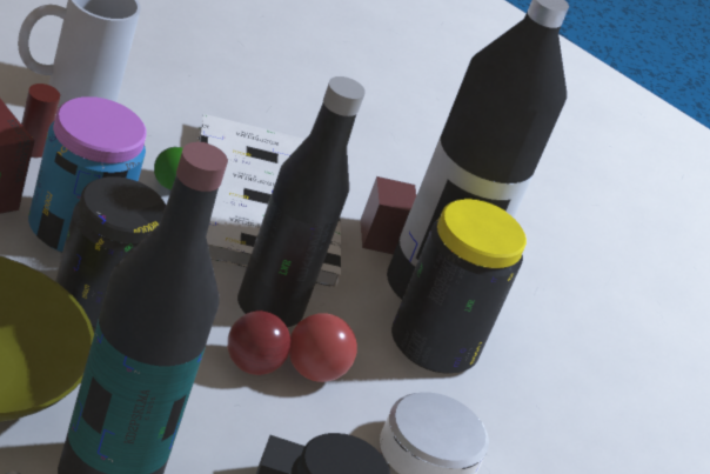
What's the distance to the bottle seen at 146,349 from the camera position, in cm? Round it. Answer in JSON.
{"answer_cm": 119}
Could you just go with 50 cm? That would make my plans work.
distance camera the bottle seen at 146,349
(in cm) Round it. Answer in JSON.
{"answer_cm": 119}
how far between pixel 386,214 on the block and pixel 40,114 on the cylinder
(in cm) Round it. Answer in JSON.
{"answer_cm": 32}
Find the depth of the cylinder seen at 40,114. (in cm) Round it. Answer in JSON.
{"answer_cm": 156}
